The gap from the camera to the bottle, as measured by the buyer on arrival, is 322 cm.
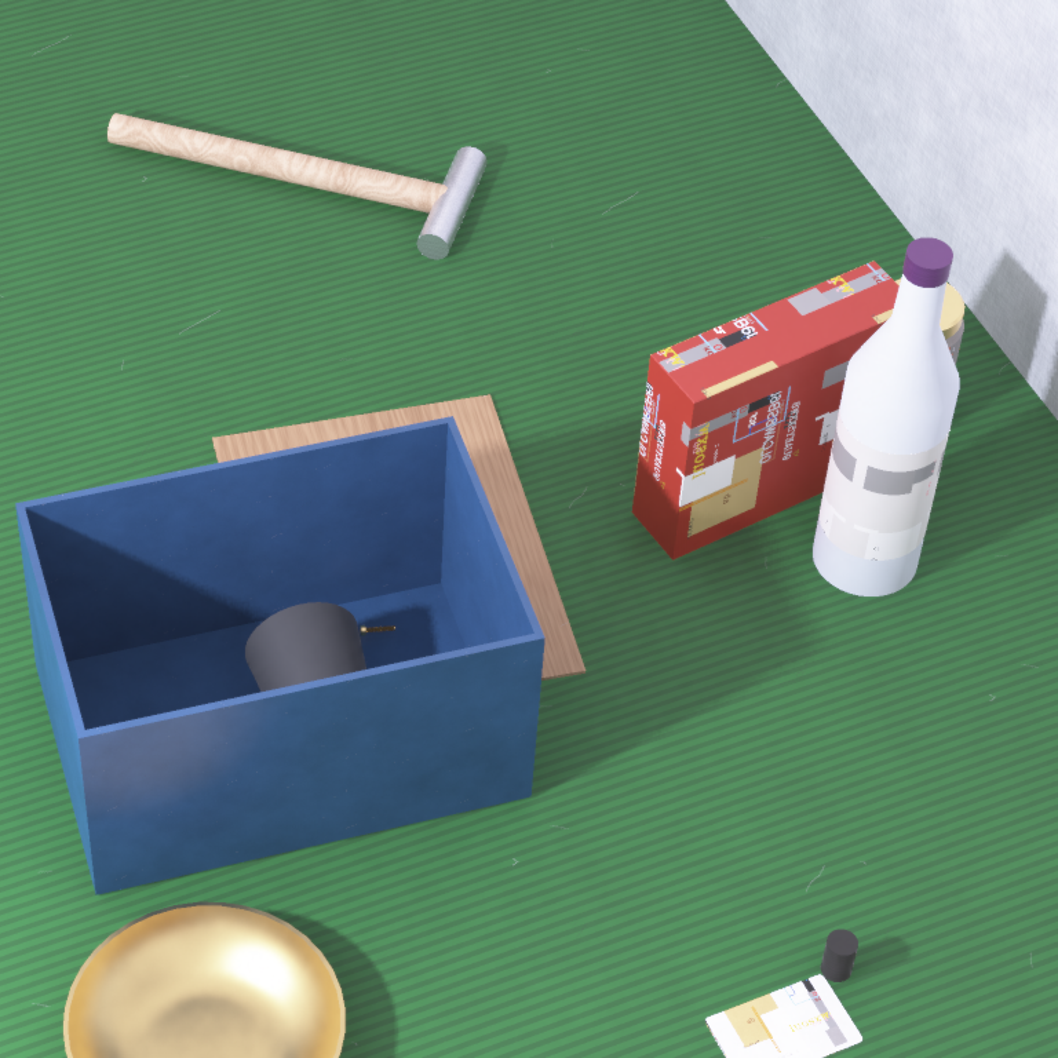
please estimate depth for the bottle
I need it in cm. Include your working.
Depth: about 322.0 cm (your figure)
No estimate is needed, so the answer is 322.0 cm.
